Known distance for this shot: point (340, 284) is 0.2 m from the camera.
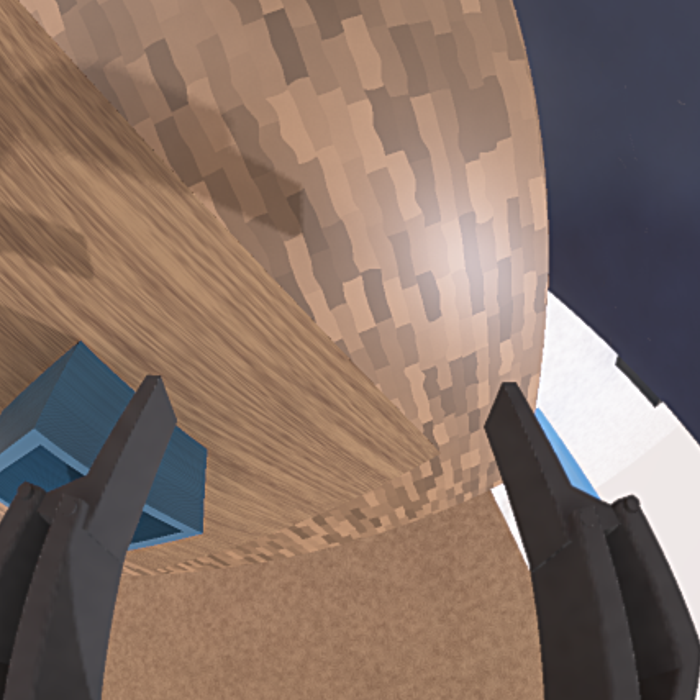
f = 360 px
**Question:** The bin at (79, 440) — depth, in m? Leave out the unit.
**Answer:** 0.153

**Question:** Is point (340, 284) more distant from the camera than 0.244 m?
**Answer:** no

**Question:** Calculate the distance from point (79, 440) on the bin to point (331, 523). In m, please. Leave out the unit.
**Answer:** 0.312

